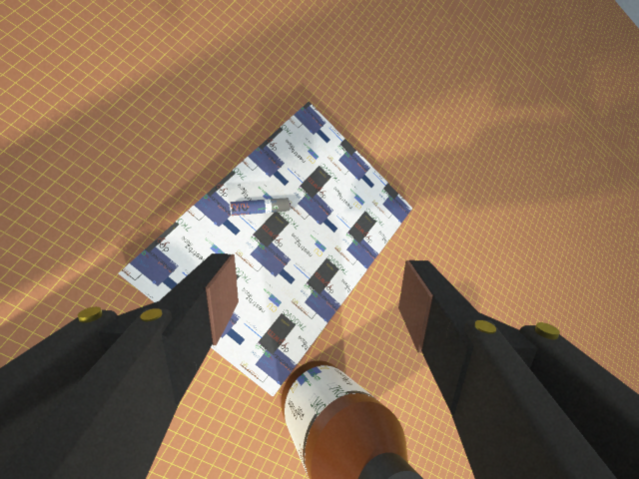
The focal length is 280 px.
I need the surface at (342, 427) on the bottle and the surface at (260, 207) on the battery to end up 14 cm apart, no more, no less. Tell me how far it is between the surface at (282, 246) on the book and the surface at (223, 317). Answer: 12 cm.
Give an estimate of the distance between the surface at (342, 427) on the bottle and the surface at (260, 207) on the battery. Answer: 14.7 cm.
